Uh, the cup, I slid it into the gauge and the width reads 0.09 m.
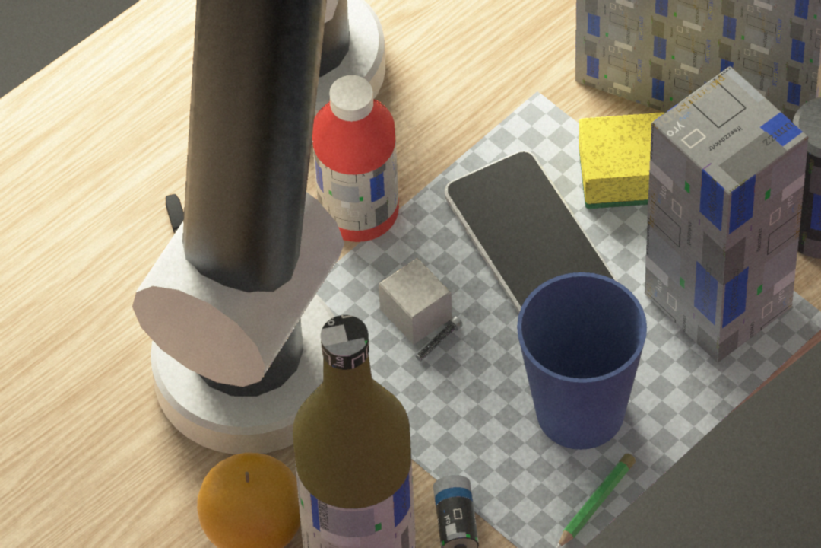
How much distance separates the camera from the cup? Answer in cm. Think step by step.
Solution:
Actual size ≈ 9.0 cm (from the question)
Opposite edges: (519, 343), (635, 375)
Size in pixels = √((635 − 519)² + (375 − 343)²) = 120 px
Focal length ≈ 4150 px
Distance from the camera = focal length × actual size ÷ size in pixels = 4150 × 9.0 ÷ 120 = 311.2 cm
